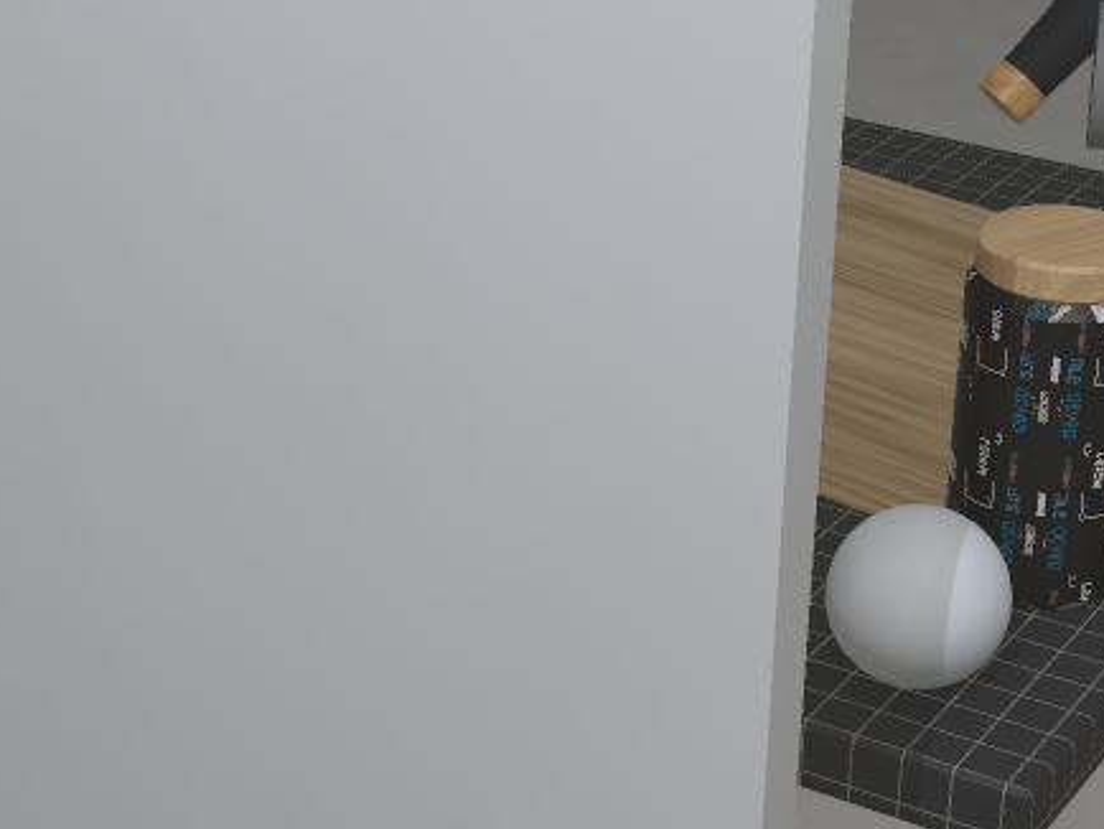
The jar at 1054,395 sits 107.7 cm from the camera.
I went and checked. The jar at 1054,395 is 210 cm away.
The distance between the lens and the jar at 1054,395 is 210 cm.
